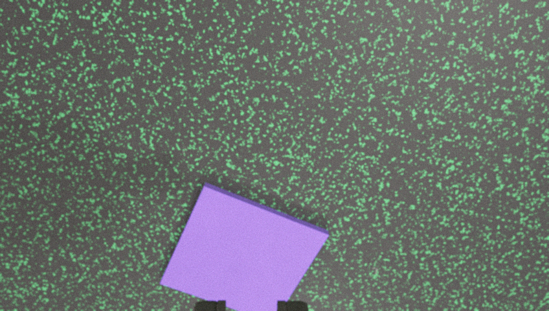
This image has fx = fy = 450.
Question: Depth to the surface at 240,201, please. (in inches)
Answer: 10 in.

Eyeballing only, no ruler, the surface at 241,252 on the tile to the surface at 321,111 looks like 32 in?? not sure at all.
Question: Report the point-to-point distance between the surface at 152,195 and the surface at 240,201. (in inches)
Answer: 2 in.

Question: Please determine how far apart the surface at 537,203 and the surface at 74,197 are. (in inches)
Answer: 10 in.

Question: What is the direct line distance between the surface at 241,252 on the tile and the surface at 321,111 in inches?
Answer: 4 in.

